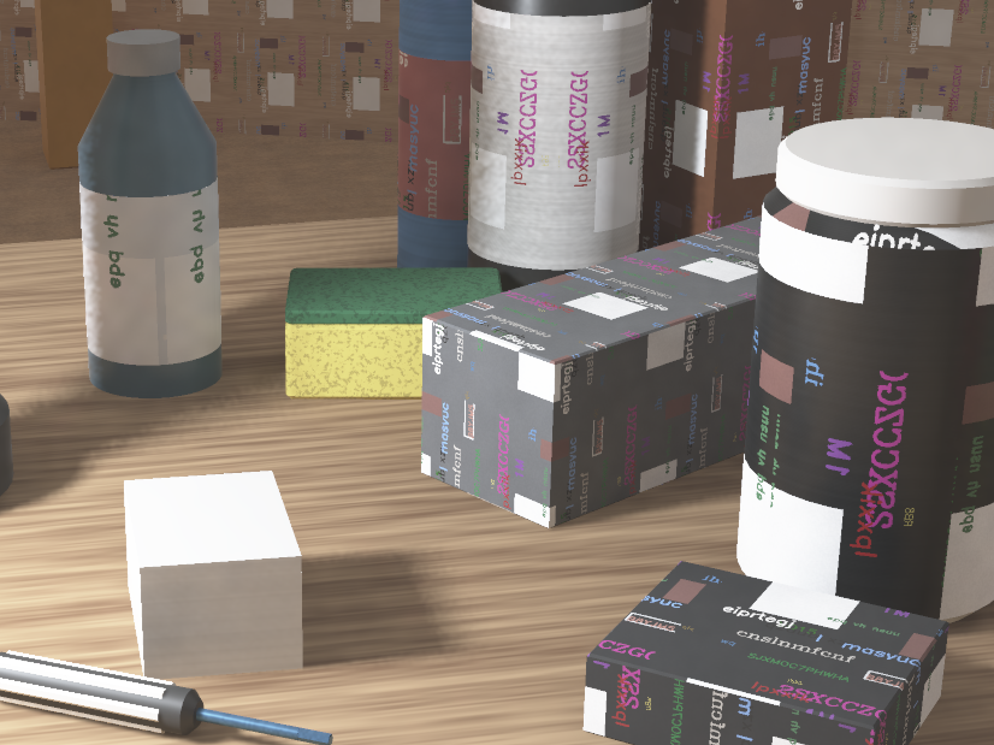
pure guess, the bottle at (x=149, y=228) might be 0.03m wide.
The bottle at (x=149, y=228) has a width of 0.06m.
